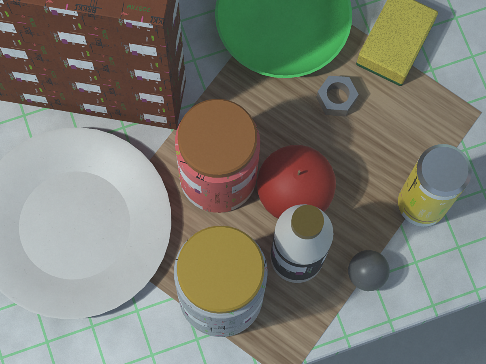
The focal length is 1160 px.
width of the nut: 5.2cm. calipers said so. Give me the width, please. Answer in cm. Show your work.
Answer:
Actual size ≈ 5.2 cm (as stated)
So the width is 5.2 cm.
